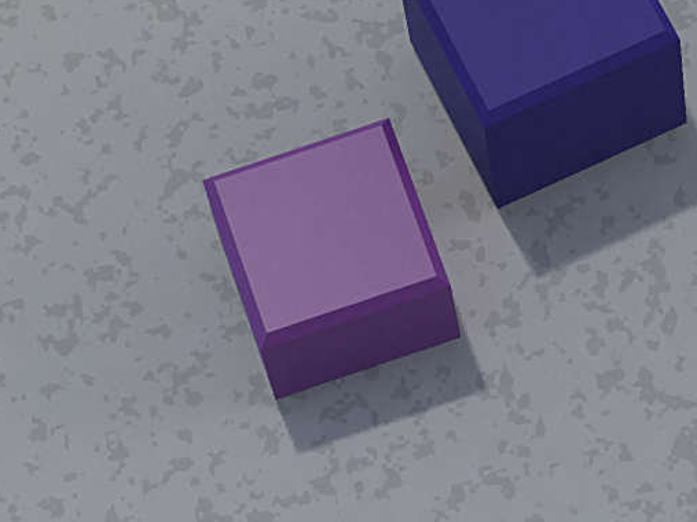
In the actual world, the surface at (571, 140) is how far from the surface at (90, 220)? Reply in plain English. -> A straight line from the surface at (571, 140) to the surface at (90, 220) would be 0.055 m long.
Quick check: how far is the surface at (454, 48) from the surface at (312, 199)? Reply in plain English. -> A string stretched from the surface at (454, 48) to the surface at (312, 199) would measure 0.022 m.
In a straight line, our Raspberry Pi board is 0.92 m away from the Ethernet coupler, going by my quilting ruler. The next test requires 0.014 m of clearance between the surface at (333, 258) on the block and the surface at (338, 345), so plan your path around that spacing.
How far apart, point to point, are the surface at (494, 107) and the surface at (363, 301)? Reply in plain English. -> Straight-line distance, the surface at (494, 107) to the surface at (363, 301): 0.025 m.
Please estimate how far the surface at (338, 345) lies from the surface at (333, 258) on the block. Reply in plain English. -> The direct distance between the surface at (333, 258) on the block and the surface at (338, 345) works out to 0.01 m.
